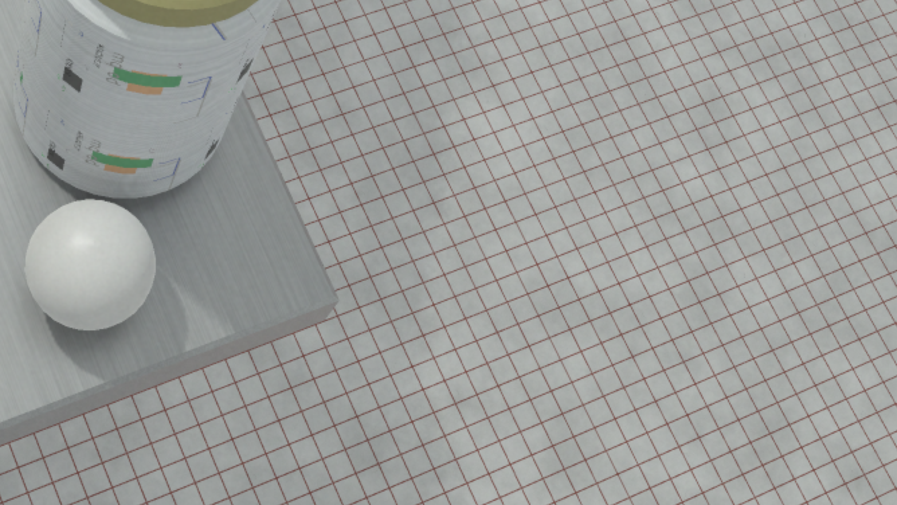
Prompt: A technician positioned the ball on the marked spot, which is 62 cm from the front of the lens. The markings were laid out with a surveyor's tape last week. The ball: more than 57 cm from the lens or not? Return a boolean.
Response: True

